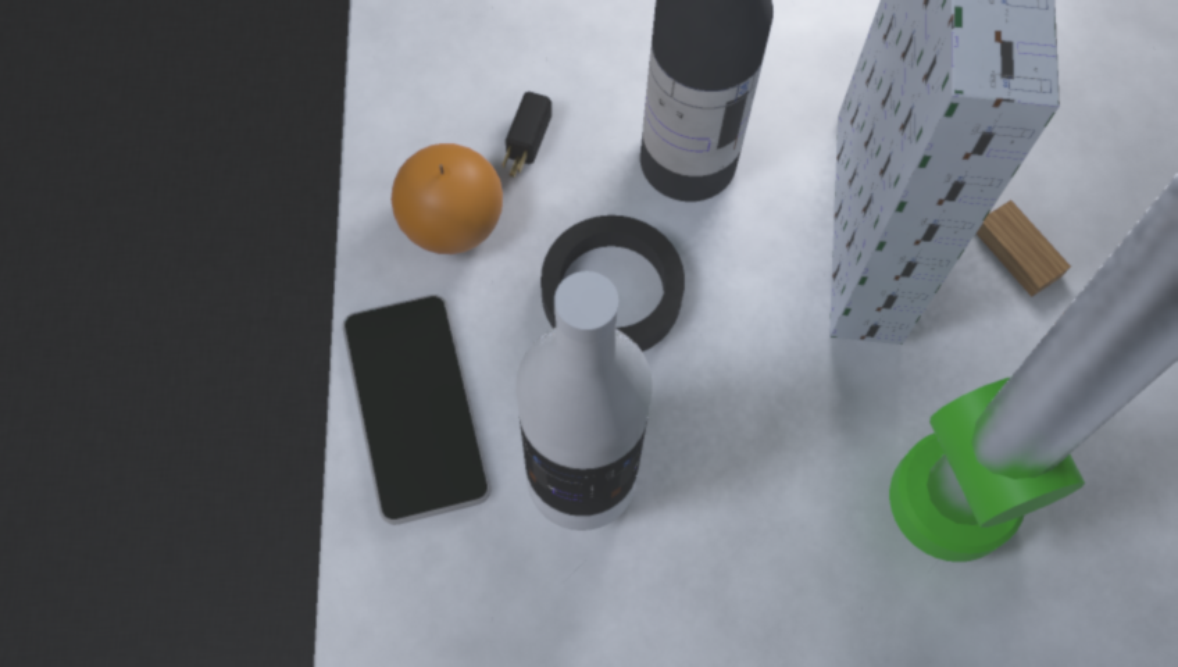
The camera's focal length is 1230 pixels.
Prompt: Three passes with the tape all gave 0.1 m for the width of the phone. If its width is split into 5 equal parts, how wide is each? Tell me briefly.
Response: It works out to 0.02 m.

